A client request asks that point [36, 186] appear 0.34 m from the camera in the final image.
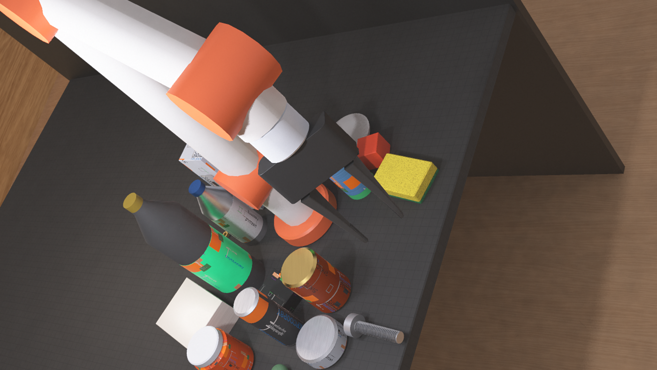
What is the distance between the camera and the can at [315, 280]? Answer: Roughly 1.31 m from the viewpoint.
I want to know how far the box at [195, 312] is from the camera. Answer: About 1.5 m from the camera.
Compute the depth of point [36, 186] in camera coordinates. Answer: 2.26 m.
